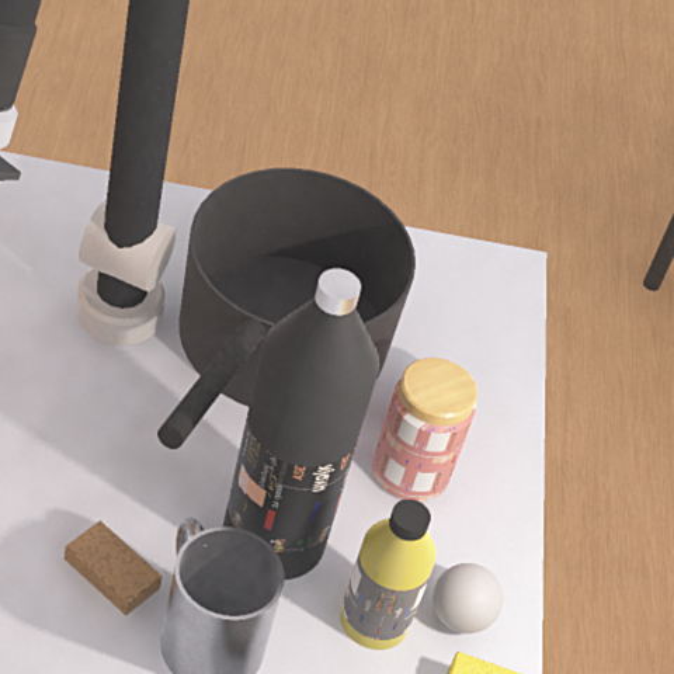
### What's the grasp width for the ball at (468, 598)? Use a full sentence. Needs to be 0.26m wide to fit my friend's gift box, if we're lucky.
The physical width of the ball at (468, 598) comes out to 0.05m.

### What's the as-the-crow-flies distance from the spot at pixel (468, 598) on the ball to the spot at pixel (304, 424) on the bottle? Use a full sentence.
In the real scene, the spot at pixel (468, 598) on the ball and the spot at pixel (304, 424) on the bottle are separated by 0.22m, point to point.

